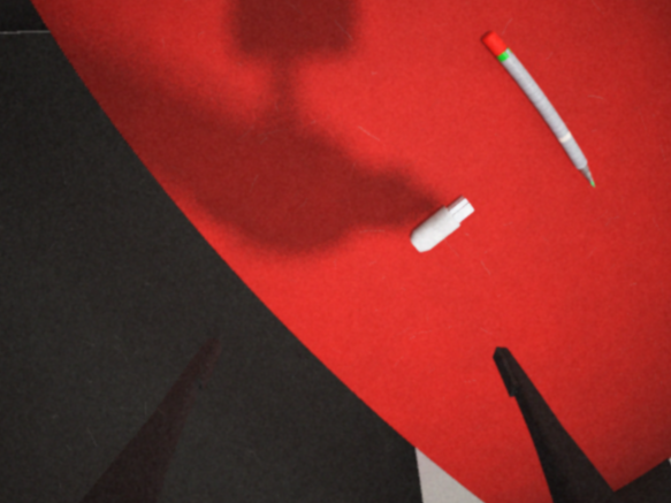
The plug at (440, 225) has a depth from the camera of 24 cm.
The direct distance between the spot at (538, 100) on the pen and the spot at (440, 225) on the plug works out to 12 cm.
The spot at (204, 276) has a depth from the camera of 79 cm.
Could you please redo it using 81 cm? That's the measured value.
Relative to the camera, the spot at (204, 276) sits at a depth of 81 cm.
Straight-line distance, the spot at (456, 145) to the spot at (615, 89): 16 cm.
